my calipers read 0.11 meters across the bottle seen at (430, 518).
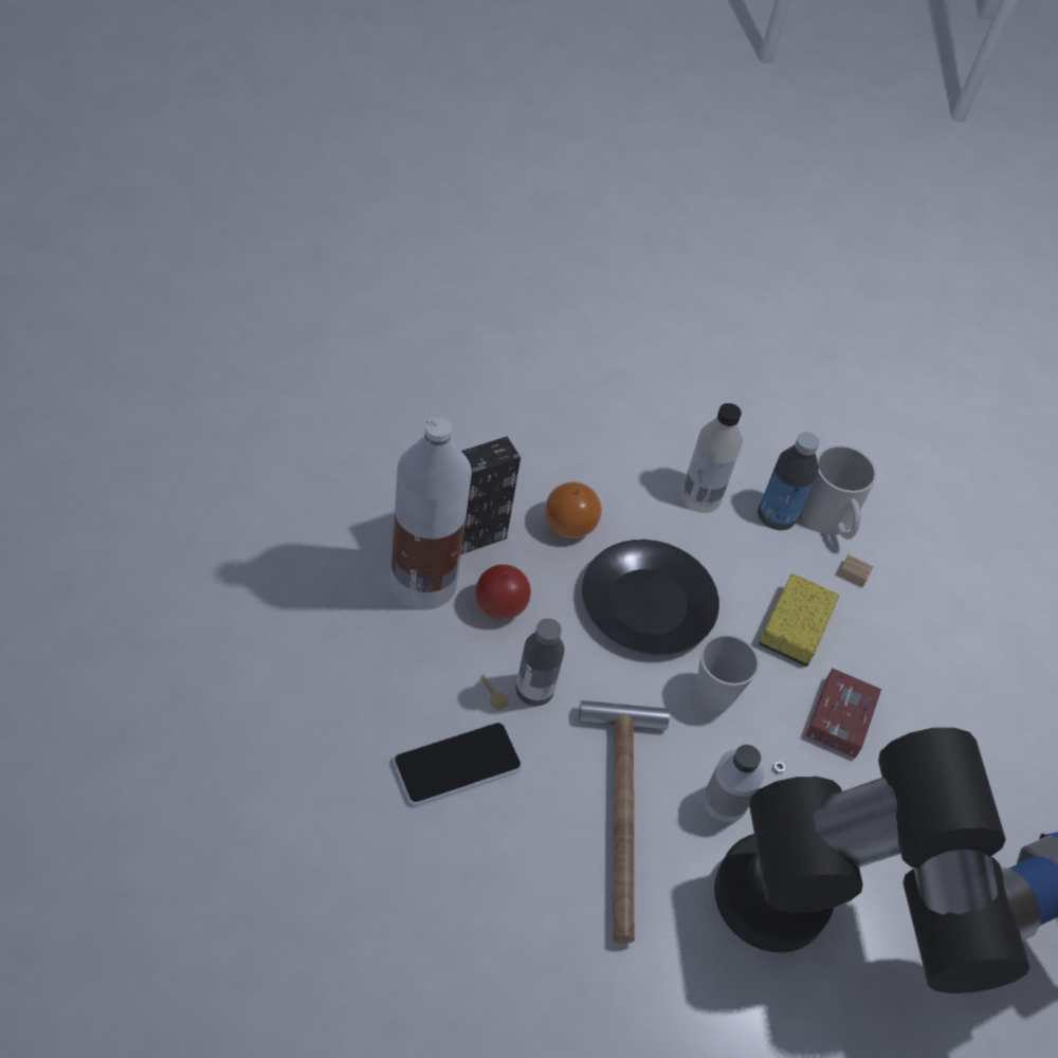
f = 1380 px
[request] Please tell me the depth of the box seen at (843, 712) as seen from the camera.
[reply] That's 2.28 meters.
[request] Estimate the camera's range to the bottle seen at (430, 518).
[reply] That's 2.15 meters.
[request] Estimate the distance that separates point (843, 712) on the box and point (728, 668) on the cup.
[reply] I get 0.2 meters.
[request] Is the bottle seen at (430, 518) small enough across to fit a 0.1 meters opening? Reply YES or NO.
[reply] NO.
